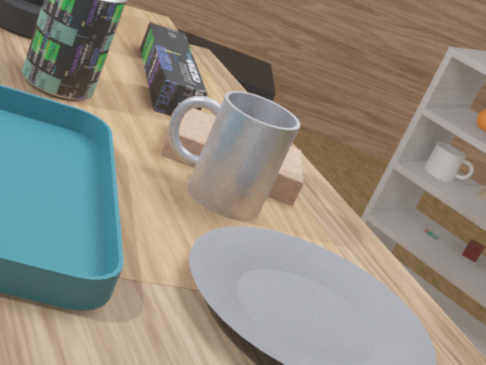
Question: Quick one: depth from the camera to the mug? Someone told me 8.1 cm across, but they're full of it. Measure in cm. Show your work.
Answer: Real size ≈ 10.4 cm
Edges: (169, 122), (278, 173)
Apparent size = √((278 - 169)² + (173 - 122)²) = 120 px
Focal length ≈ 880 px
Depth = focal length × real size / apparent size = 880 × 10.4 / 120 = 76.3 cm
